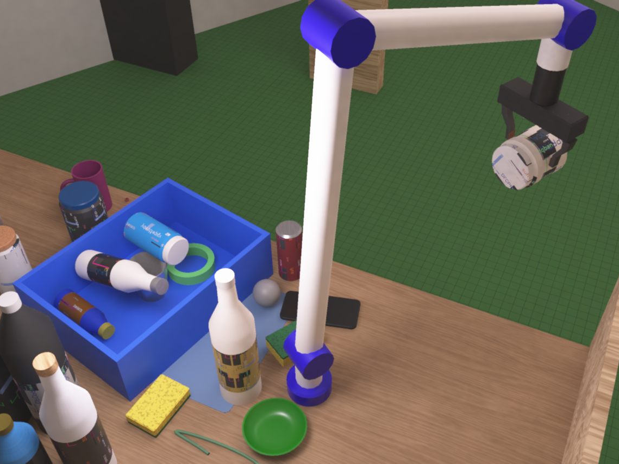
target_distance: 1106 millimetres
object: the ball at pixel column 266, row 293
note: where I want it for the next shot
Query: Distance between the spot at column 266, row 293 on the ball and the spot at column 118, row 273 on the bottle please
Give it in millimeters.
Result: Straight line: 288 millimetres.
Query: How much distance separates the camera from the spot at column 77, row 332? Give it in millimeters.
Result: It's roughly 1225 millimetres from the lens.
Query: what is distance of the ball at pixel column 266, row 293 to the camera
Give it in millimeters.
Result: Estimated at 1378 millimetres.
